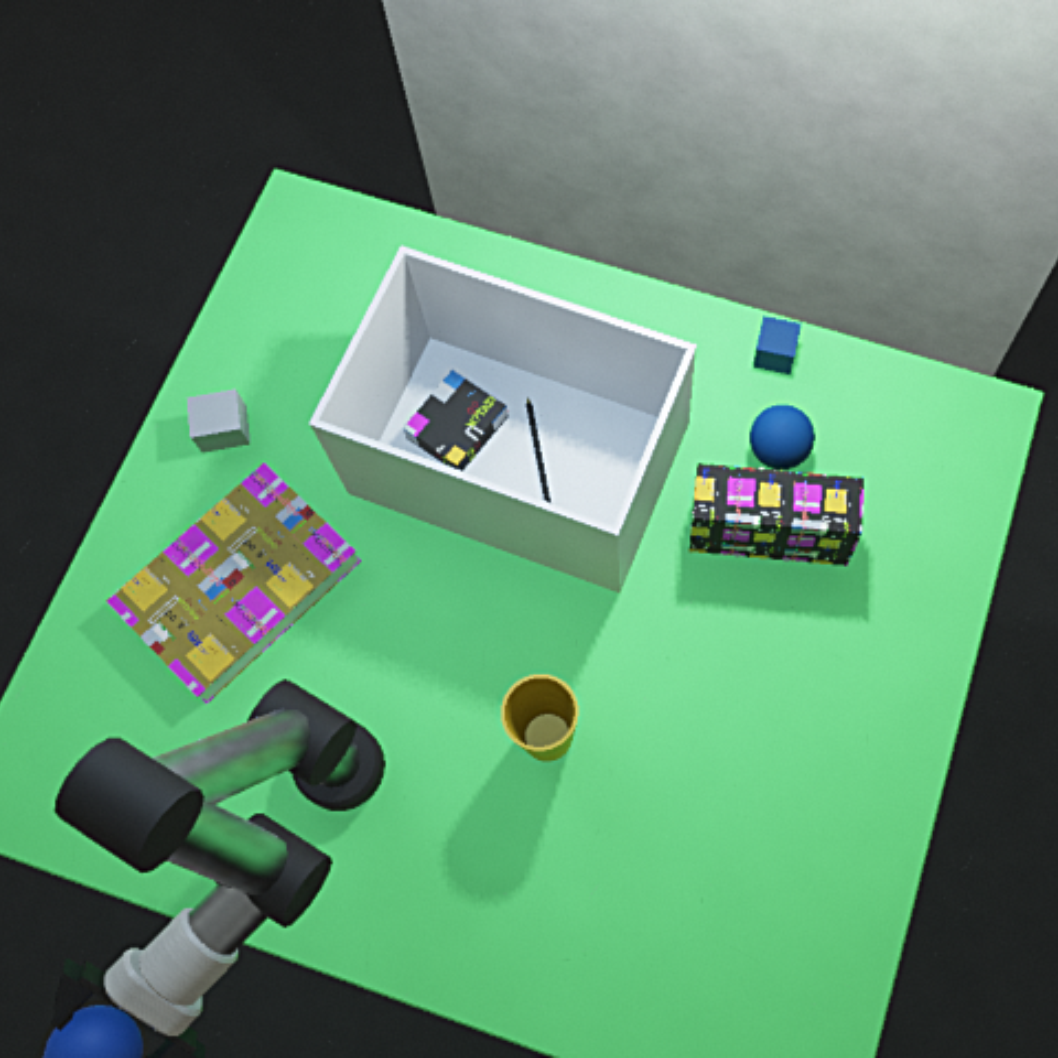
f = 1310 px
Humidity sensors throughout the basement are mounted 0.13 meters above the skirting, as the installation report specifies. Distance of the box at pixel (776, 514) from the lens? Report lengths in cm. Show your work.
Physical size ≈ 15.7 cm
Opposite edges: (692, 507), (859, 522)
Apparent size = √((859 - 692)² + (522 - 507)²) = 168 px
Depth = focal length × physical size / apparent size = 1310 × 15.7 / 168 = 122.4 cm
